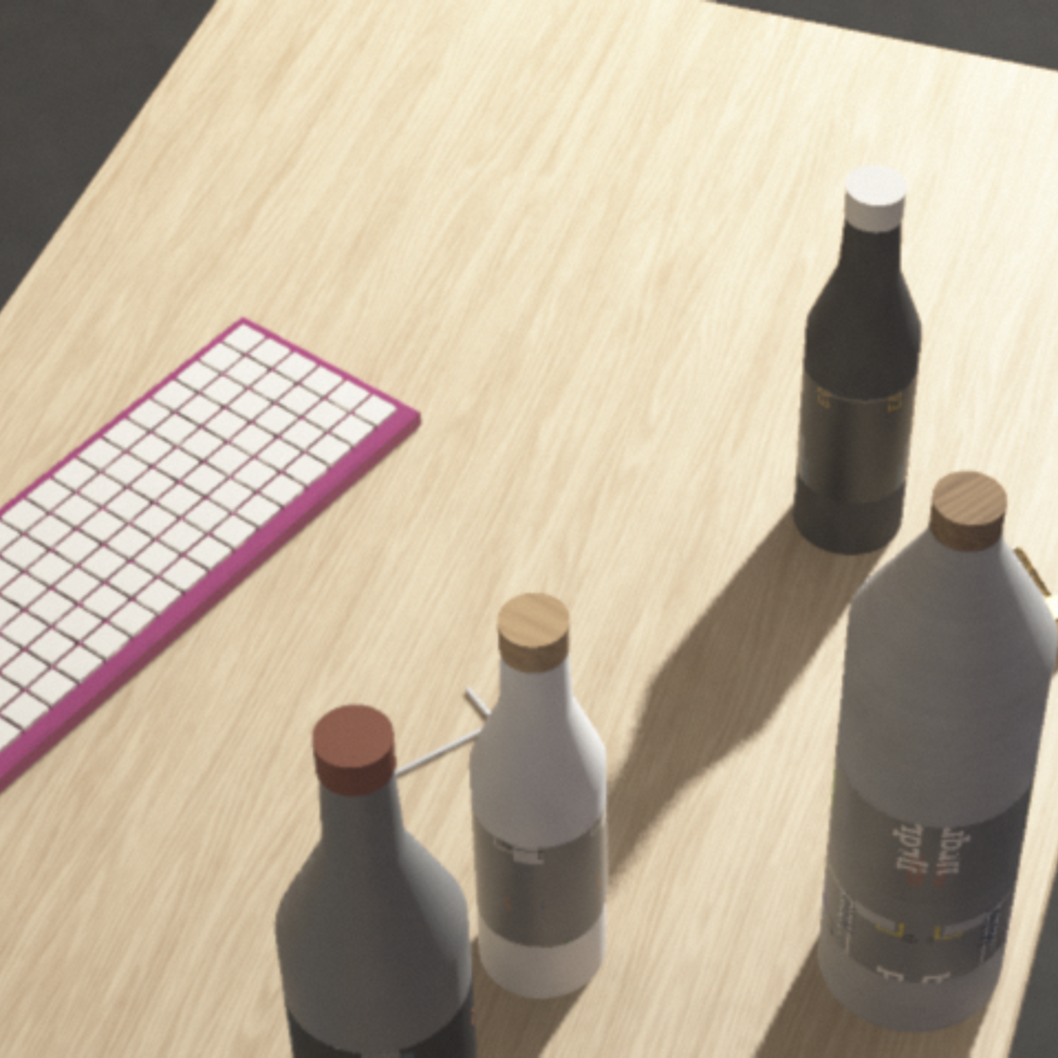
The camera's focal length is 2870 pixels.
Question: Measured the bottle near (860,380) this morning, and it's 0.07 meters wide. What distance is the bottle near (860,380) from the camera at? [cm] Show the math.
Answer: True size ≈ 7.0 cm (given)
Edge pixels: (803, 356), (917, 364)
Apparent size = √((917 - 803)² + (364 - 356)²) = 114 px
Depth = focal length · true size / apparent size = 2870 · 7.0 / 114 = 176.2 cm
